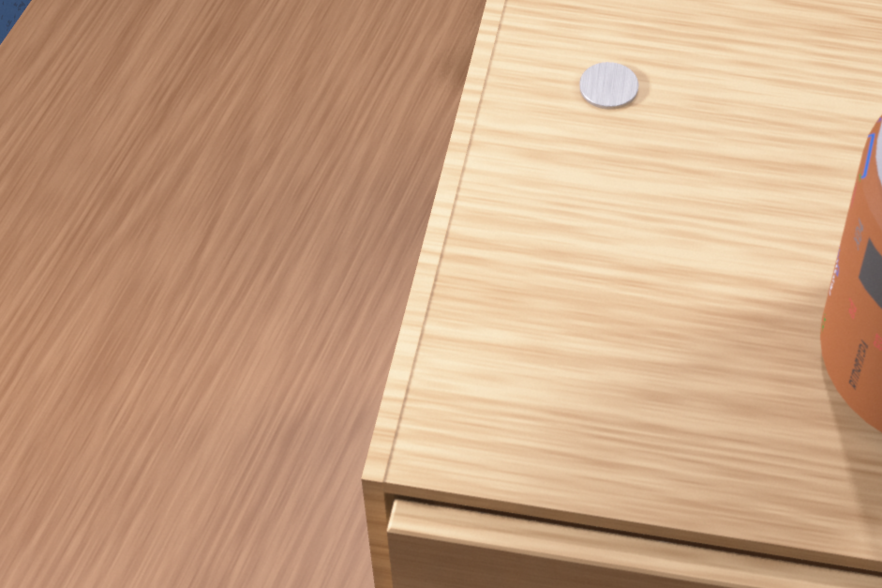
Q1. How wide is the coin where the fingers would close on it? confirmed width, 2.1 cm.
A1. 2.1 cm.

